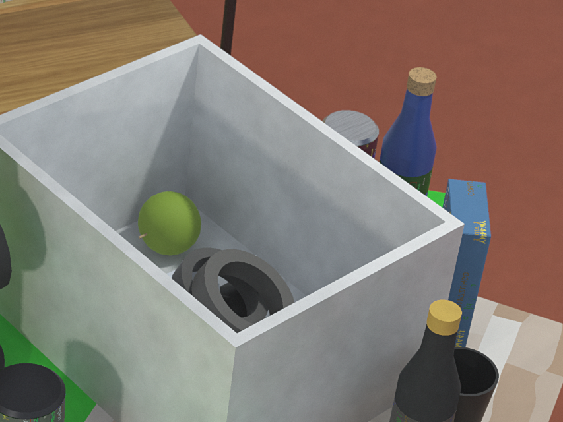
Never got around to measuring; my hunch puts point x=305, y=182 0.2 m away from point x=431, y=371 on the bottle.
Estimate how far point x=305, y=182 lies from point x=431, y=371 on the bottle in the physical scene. 0.32 m
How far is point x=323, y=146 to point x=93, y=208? 0.29 m
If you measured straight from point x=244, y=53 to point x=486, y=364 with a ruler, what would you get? 1.96 m
